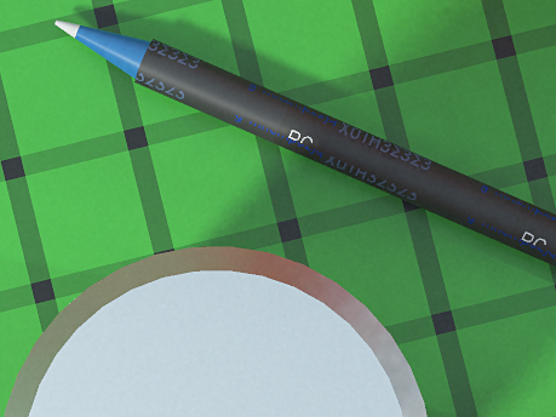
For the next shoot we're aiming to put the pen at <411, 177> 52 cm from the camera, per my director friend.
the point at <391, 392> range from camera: 33.3 cm
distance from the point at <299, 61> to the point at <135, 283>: 13.6 cm
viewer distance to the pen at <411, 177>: 45 cm
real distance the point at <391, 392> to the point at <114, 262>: 13.4 cm
